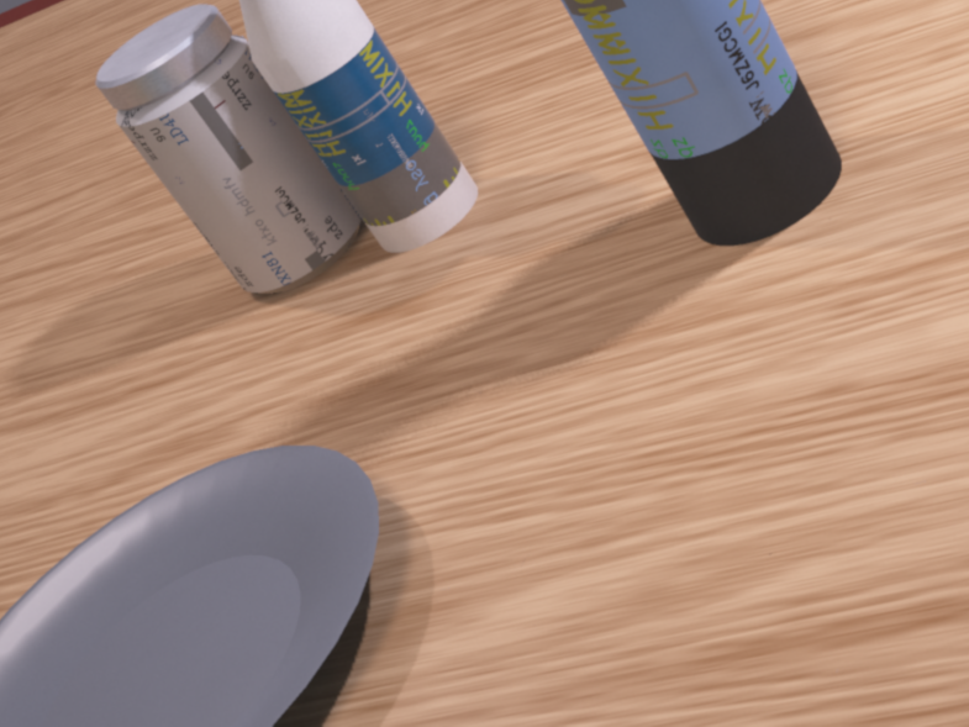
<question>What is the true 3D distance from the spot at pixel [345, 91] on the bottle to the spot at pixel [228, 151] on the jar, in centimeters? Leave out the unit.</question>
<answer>6.2</answer>
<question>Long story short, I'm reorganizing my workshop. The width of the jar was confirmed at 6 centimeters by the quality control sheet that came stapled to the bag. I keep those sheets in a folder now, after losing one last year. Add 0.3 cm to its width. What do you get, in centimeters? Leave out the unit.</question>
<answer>6.3</answer>
